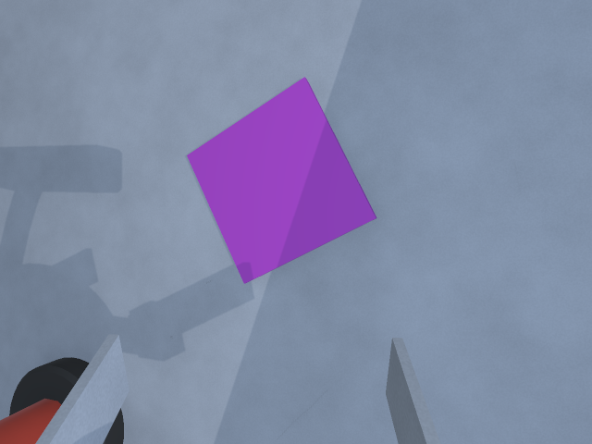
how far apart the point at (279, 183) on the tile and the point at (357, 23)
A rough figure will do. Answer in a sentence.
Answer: The 3D distance between the point at (279, 183) on the tile and the point at (357, 23) comes to 10 centimeters.
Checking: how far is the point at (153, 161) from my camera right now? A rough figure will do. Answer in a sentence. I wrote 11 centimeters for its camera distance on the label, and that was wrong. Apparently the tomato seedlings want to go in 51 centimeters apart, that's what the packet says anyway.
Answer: The depth of the point at (153, 161) is 27 centimeters.
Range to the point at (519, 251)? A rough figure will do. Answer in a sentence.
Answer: The z-distance from the camera to the point at (519, 251) is 20 centimeters.
